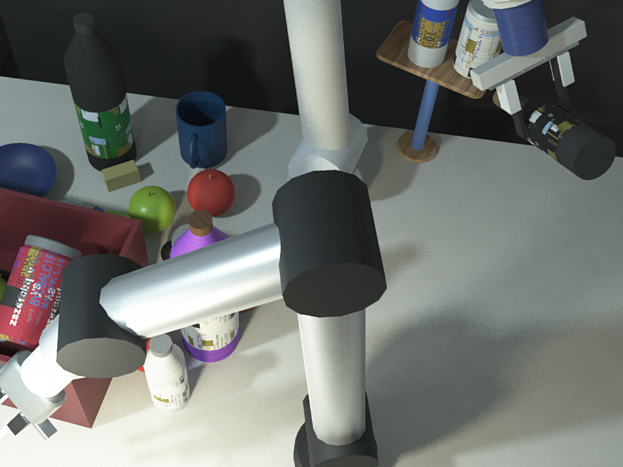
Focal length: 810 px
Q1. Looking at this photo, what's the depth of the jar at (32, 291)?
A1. 1065 mm

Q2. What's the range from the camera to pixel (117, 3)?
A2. 1530 mm

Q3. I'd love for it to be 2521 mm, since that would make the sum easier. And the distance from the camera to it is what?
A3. 1530 mm

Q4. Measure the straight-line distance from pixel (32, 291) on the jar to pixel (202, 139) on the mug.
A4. 443 mm

